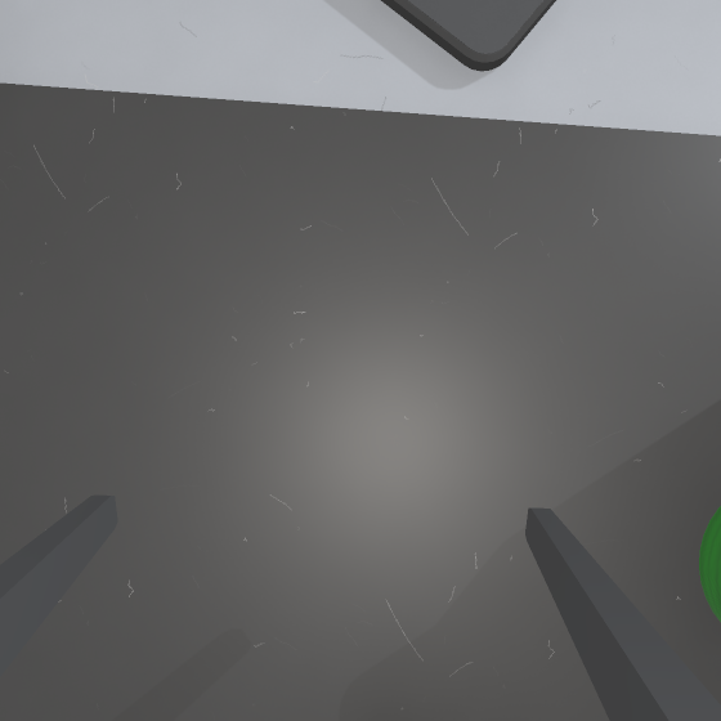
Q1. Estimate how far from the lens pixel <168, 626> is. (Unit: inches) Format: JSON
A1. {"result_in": 7}

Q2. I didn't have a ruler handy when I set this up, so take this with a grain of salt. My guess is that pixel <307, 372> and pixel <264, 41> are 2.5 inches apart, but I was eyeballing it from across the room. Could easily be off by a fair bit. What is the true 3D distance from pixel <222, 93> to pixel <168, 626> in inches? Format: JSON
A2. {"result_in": 7.9}

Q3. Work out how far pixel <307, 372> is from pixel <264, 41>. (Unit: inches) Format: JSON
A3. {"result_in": 5}

